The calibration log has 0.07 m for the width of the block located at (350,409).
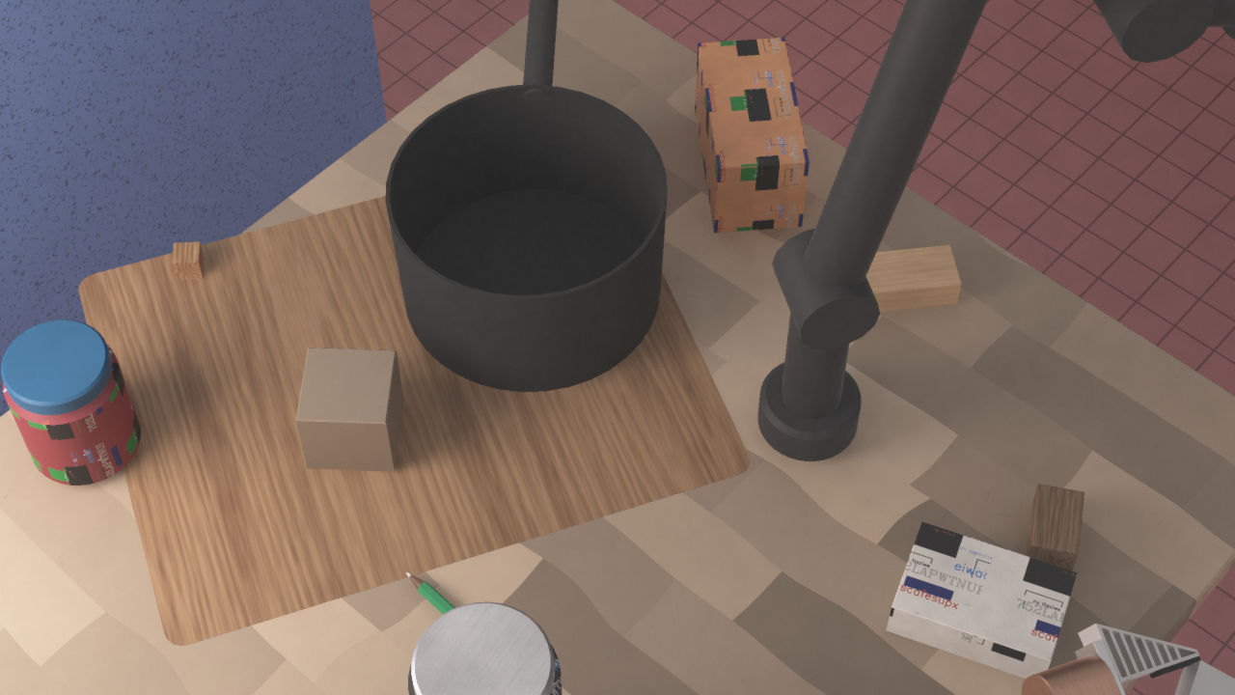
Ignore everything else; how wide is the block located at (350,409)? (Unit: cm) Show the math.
Real span = 7.0 cm (given)
Answer: 7.0 cm
